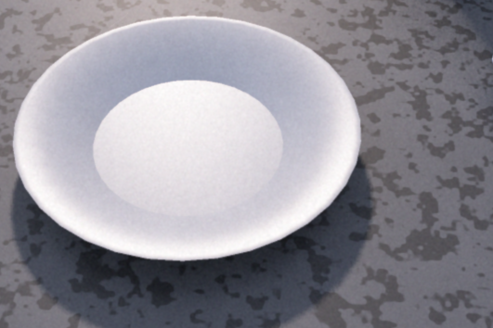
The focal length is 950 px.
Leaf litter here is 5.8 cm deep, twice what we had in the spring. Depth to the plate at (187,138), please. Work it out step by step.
Real span ≈ 15.1 cm
Edge pixels: (13, 138), (360, 138)
Apparent span = 360 - 13 = 347 px
Depth = focal length × real span / apparent span = 950 × 15.1 / 347 = 41.3 cm
